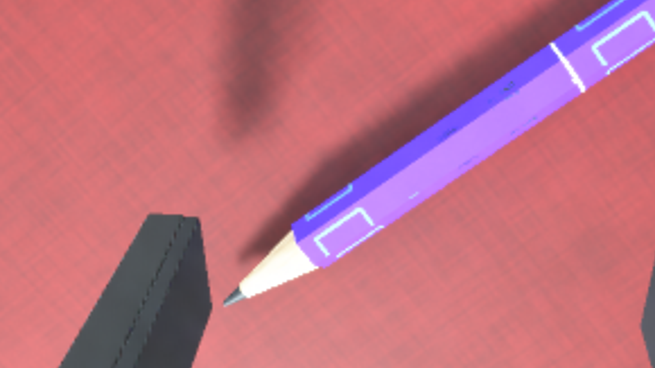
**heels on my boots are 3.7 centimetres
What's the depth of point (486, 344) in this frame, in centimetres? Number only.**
14.2

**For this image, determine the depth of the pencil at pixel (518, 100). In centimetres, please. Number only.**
12.1

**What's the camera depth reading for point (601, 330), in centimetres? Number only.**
13.9

